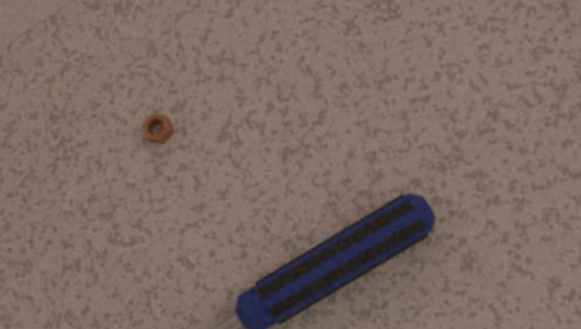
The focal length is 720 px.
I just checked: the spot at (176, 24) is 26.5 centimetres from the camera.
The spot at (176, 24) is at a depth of 26.5 centimetres.
